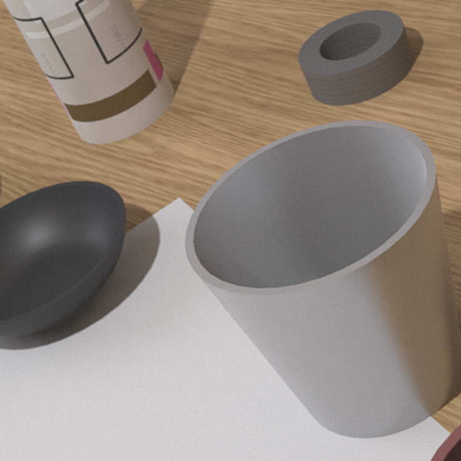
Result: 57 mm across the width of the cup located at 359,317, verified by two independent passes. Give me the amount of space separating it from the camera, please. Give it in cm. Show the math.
True size = 5.7 cm (your figure)
Opposite edges: (218, 300), (449, 265)
Apparent size = sqrt((449 - 218)^2 + (300 - 265)^2) = 234 px
Focal length: about 1190 px
Depth = focal length * true size / apparent size = 1190 * 5.7 / 234 = 29.0 cm
